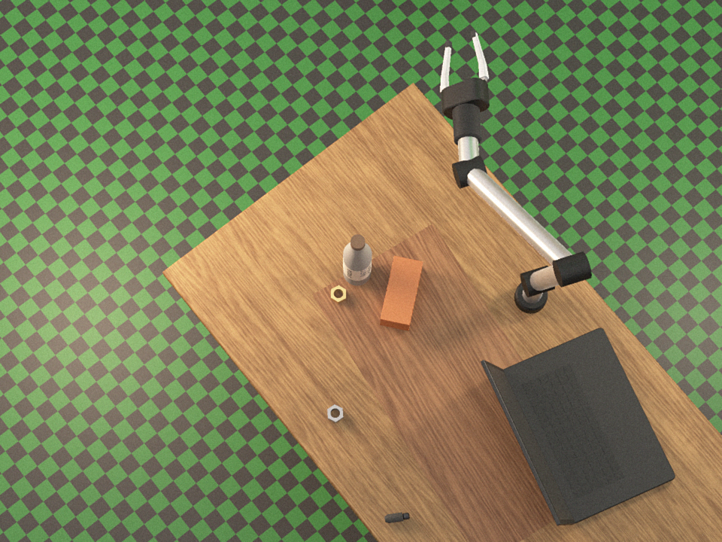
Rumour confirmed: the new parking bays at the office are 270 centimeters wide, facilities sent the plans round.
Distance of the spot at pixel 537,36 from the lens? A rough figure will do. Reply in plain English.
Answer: The spot at pixel 537,36 sits about 435 centimeters away.
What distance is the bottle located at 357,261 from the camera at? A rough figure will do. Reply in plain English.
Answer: Approximately 329 centimeters.
